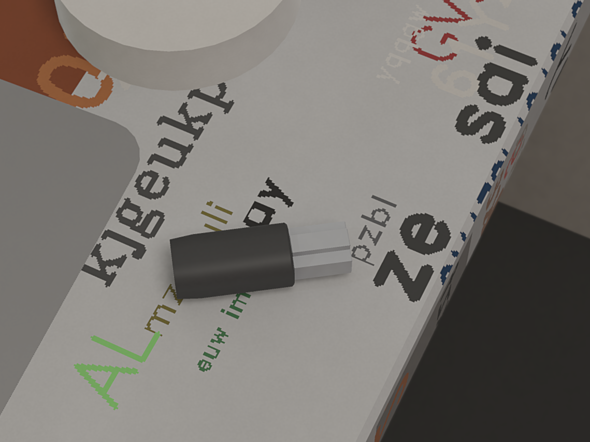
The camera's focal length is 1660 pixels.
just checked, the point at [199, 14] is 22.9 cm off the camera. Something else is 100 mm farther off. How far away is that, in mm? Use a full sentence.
It works out to 329 mm.

